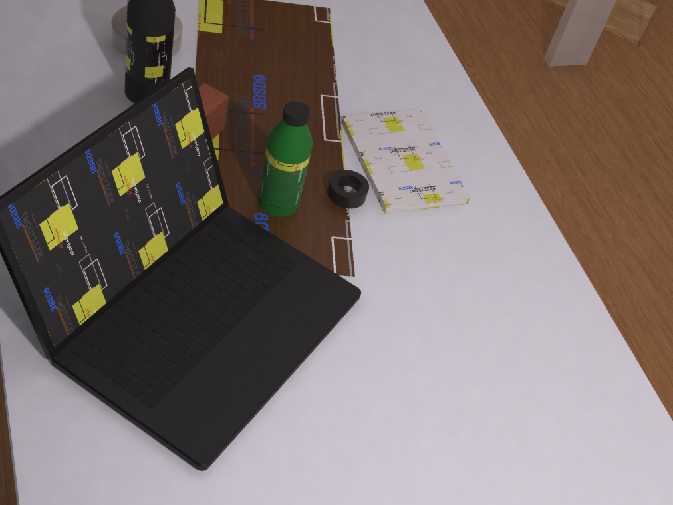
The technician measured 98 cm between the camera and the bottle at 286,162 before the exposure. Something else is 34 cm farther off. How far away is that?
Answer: 132 cm
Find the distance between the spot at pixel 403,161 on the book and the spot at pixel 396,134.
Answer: 4.6 cm
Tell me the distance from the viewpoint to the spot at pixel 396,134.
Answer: 115.2 cm
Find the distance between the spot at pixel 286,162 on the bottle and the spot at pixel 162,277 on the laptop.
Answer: 17 cm
